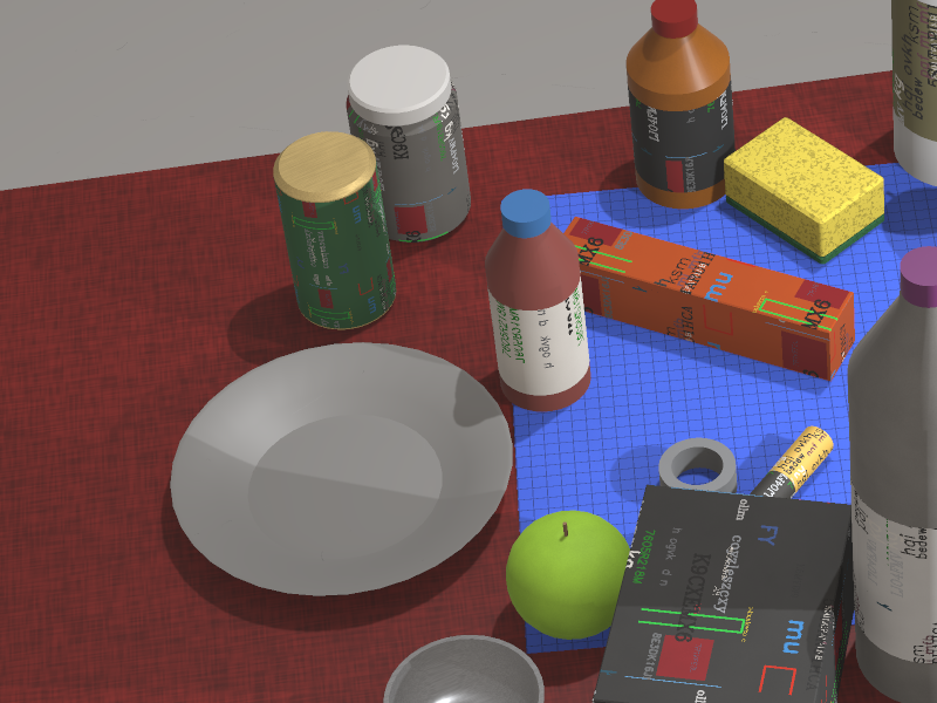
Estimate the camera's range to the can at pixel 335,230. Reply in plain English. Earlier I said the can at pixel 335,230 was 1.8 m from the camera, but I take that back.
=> The range from the camera to the can at pixel 335,230 is 2.18 m.
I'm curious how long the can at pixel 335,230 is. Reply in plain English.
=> Along its longest axis, the can at pixel 335,230 measures 0.13 m.
